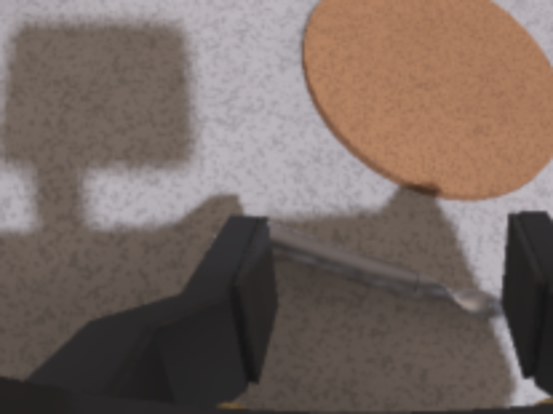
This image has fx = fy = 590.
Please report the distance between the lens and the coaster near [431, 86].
17.1 centimetres

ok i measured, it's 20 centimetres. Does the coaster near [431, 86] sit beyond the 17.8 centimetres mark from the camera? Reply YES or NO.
YES

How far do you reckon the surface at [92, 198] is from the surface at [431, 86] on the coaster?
12.1 centimetres

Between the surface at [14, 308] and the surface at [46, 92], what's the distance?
7 centimetres

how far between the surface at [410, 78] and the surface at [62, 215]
12.5 centimetres

